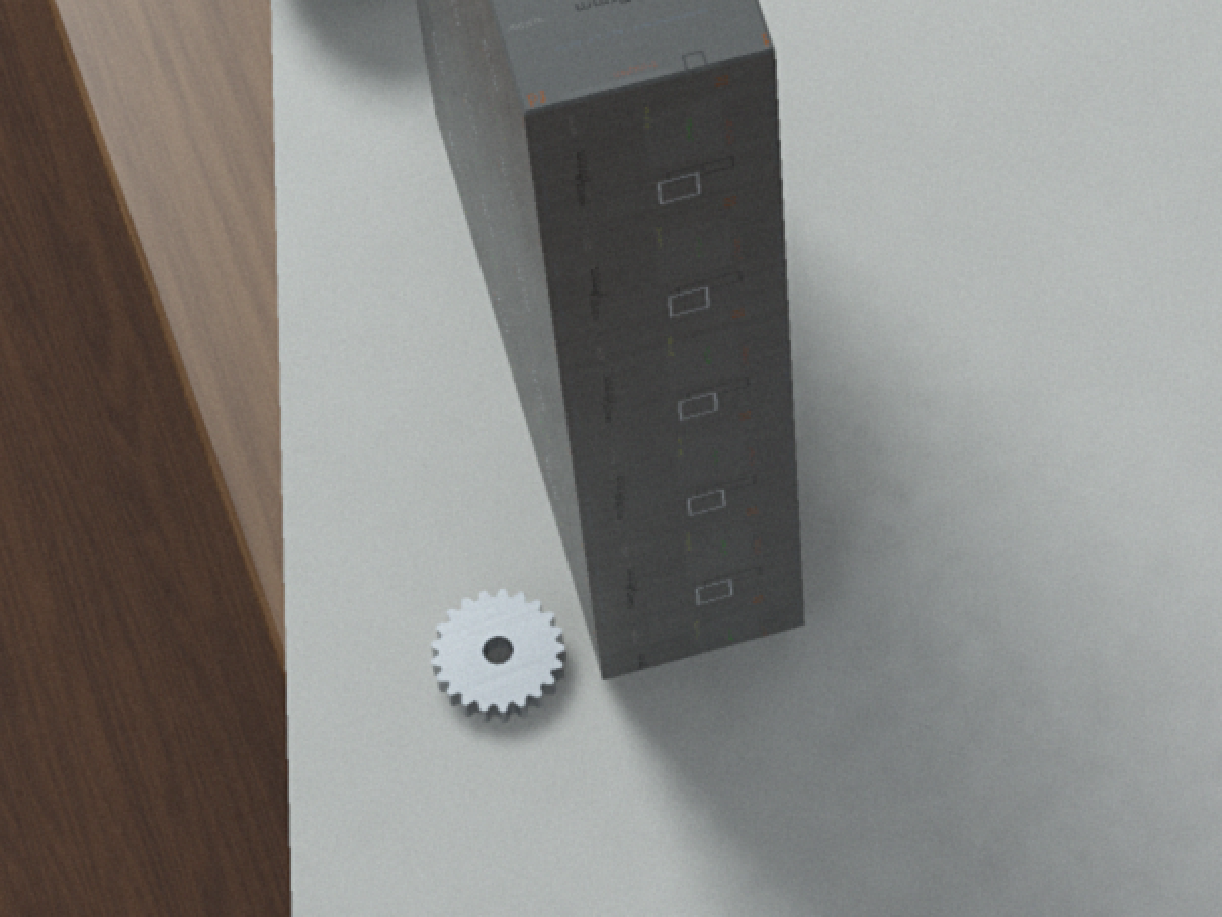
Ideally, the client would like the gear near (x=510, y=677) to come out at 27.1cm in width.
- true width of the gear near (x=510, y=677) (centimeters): 3.5
